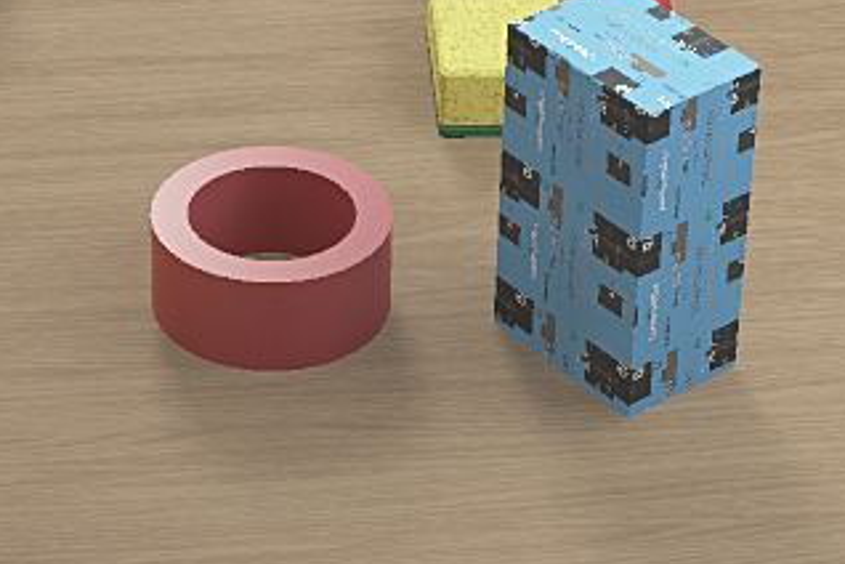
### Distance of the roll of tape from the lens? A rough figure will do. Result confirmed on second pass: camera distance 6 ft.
6 ft

